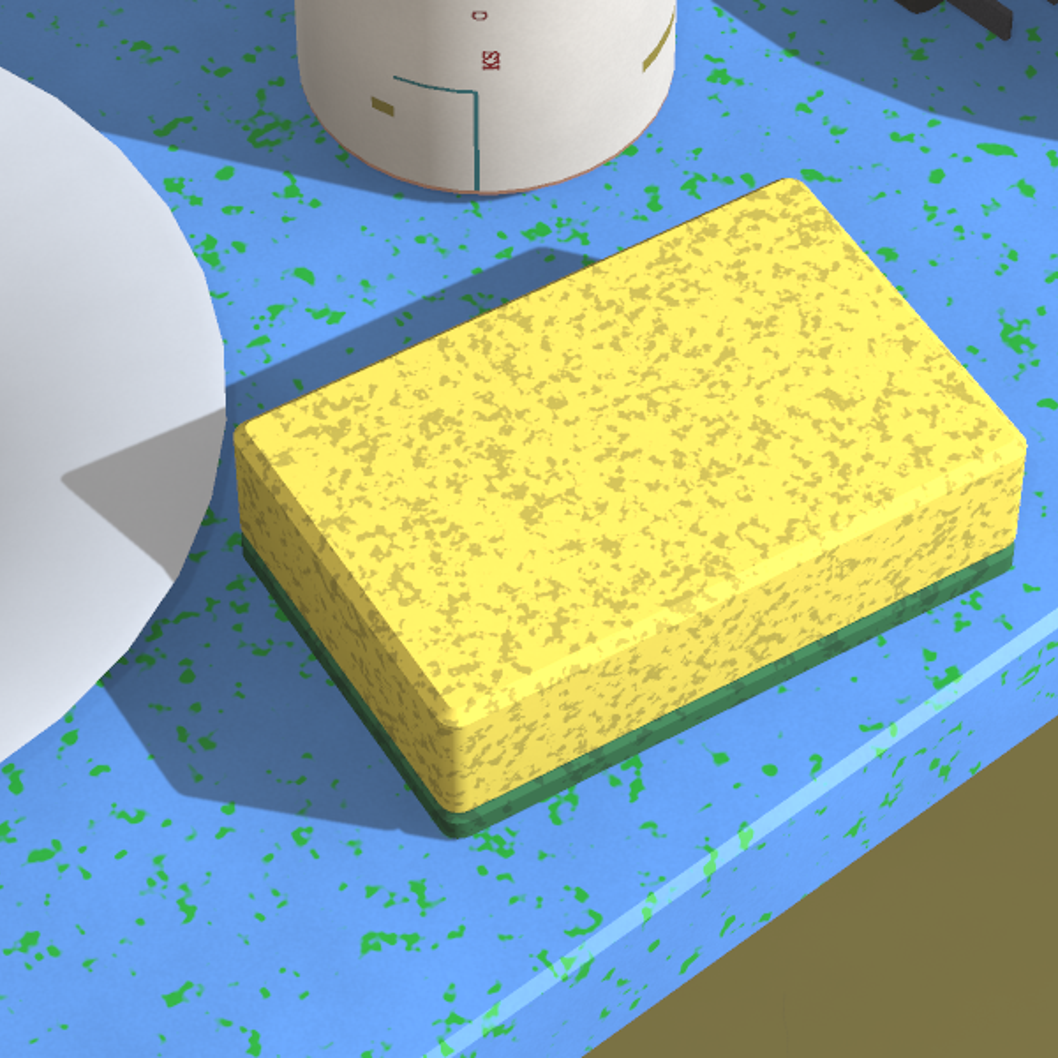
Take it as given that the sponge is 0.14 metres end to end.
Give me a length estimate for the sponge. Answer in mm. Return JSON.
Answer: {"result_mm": 140}
